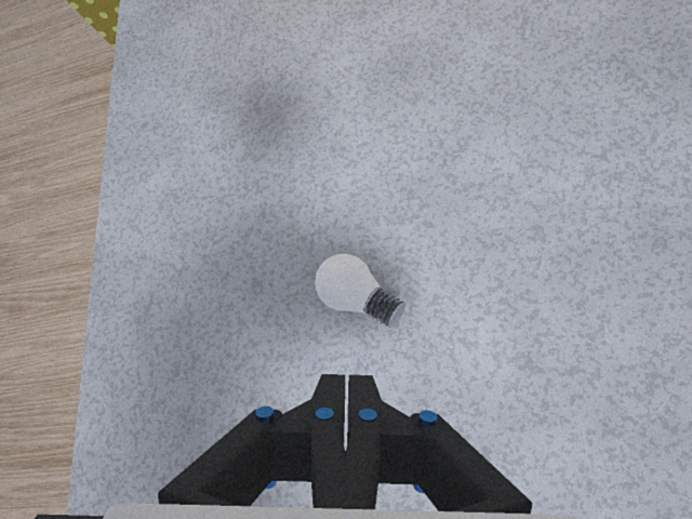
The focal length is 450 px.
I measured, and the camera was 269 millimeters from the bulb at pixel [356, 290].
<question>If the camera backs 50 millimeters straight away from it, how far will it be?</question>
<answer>319 millimeters</answer>
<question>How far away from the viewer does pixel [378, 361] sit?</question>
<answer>283 millimeters</answer>
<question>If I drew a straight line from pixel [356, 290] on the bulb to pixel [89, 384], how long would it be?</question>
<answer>222 millimeters</answer>
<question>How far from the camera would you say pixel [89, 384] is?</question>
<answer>334 millimeters</answer>
